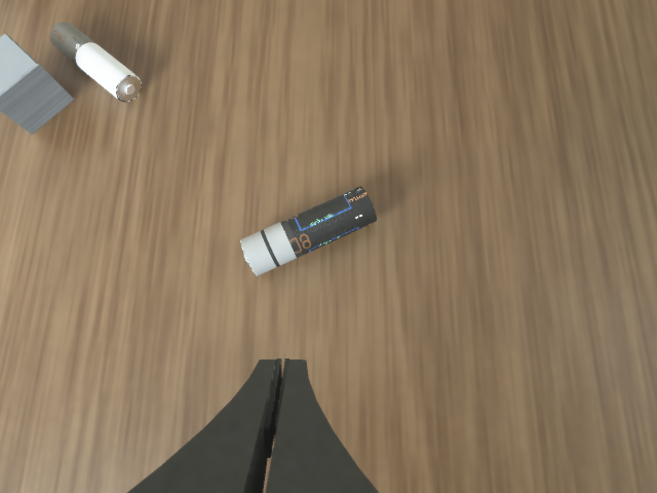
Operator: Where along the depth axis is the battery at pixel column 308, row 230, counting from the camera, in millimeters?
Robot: 222 mm.
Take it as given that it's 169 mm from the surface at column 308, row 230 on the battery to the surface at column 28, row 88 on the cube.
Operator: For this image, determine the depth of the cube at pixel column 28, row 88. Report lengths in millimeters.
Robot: 230 mm.
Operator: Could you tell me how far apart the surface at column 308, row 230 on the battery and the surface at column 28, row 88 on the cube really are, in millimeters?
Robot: 169 mm.
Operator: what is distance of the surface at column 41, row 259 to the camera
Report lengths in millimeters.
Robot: 227 mm.
